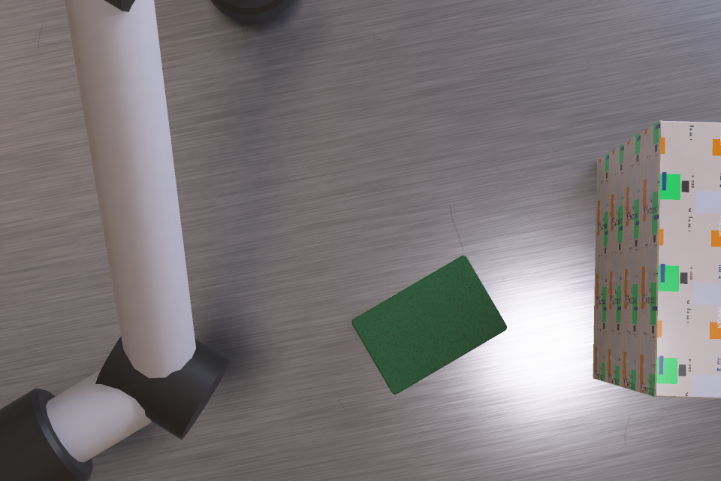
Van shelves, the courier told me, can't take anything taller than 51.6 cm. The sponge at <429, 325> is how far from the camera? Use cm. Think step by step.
Real span ≈ 6.2 cm
Edges: (407, 287), (450, 361)
Span in the image = √((450 − 407)² + (361 − 287)²) = 86 px
Focal length ≈ 1340 px
Distance from the camera = focal length × real span ÷ span in the image = 1340 × 6.2 ÷ 86 = 96.6 cm
